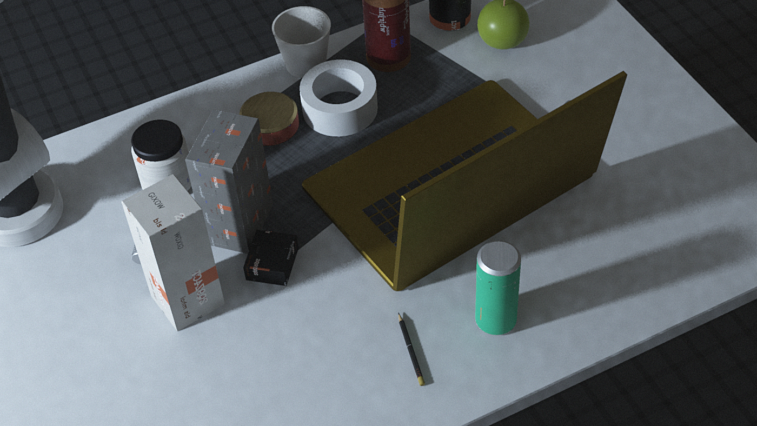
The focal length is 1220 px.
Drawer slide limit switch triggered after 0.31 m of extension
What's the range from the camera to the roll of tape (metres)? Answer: Approximately 1.76 m.
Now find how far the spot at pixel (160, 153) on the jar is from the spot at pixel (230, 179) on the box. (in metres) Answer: Approximately 0.16 m.
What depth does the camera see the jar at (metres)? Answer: Approximately 1.66 m.
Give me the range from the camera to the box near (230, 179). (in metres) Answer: Approximately 1.54 m.
